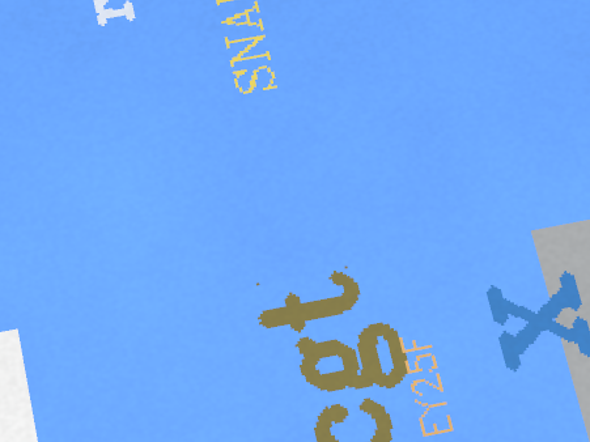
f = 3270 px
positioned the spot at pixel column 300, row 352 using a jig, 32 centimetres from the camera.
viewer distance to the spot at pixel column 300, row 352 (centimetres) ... 32
